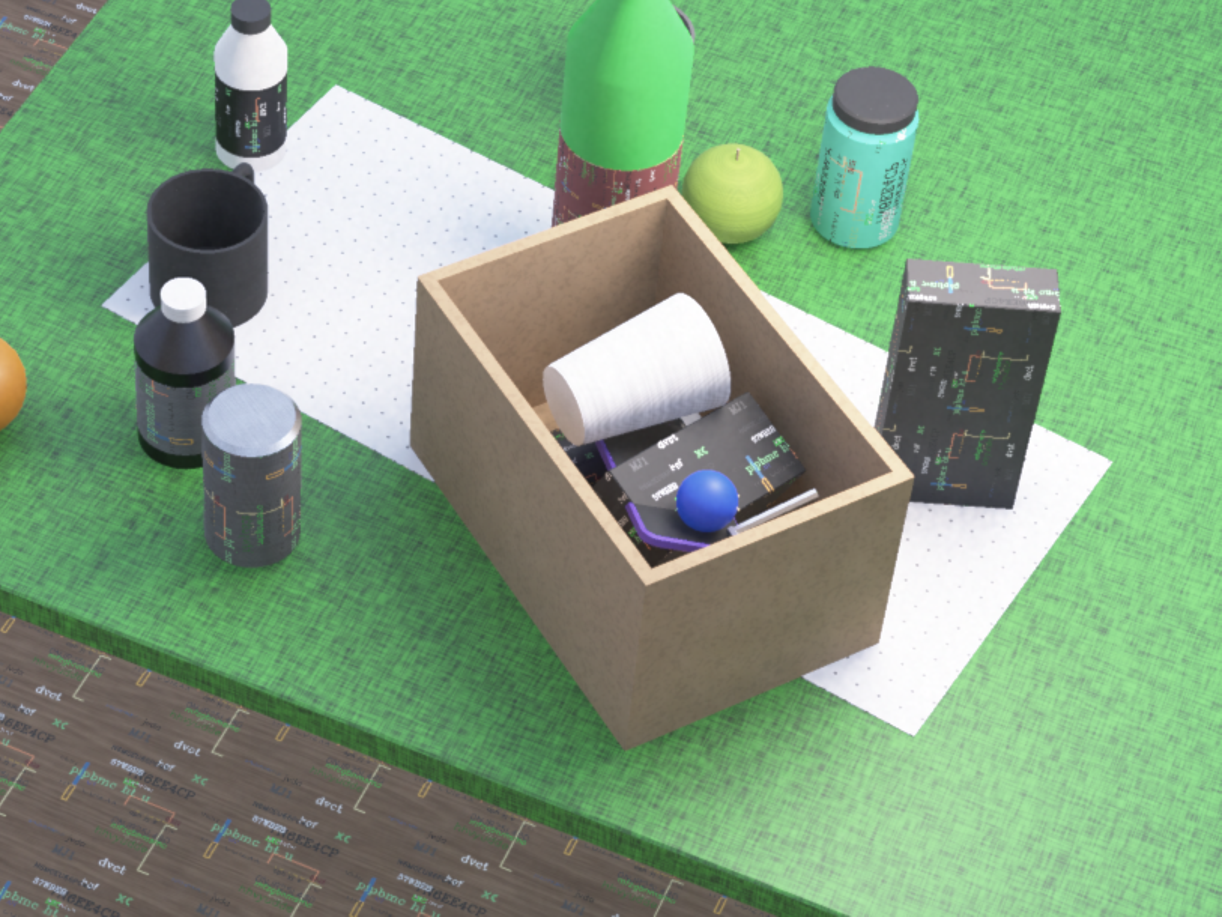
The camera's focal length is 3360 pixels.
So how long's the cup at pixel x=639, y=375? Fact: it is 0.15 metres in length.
0.15 metres
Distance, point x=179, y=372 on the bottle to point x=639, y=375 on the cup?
0.4 metres
